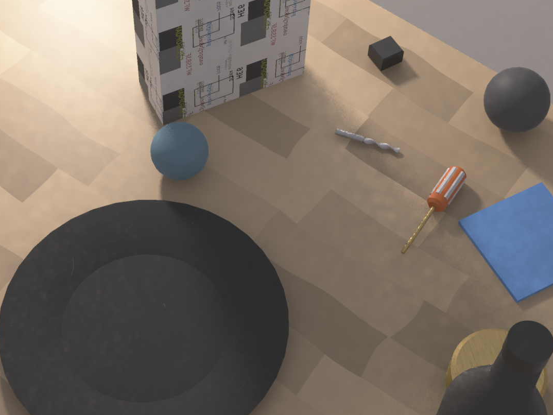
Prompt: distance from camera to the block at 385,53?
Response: 1236 mm

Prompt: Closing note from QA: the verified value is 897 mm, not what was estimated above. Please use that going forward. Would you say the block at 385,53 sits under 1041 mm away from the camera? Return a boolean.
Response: True

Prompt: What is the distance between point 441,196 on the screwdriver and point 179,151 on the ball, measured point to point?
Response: 186 mm

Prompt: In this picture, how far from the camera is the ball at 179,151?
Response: 810 mm

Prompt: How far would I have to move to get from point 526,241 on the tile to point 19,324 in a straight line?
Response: 351 mm

